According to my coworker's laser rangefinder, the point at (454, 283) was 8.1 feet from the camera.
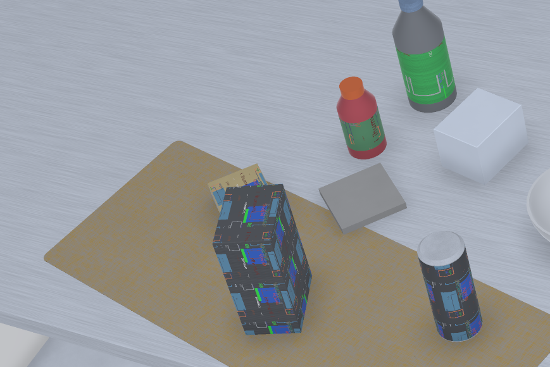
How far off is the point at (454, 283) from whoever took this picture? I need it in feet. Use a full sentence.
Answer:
The camera is separated from the point at (454, 283) by 8.1 feet.
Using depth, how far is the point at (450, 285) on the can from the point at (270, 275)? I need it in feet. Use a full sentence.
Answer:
Taking depth into account, the point at (450, 285) on the can and the point at (270, 275) are 0.9 feet apart.
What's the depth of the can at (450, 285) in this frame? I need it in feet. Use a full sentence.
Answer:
The z-distance from the camera to the can at (450, 285) is 8.1 feet.
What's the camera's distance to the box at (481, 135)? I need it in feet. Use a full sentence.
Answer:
The camera sees the box at (481, 135) at a depth of 9 feet.
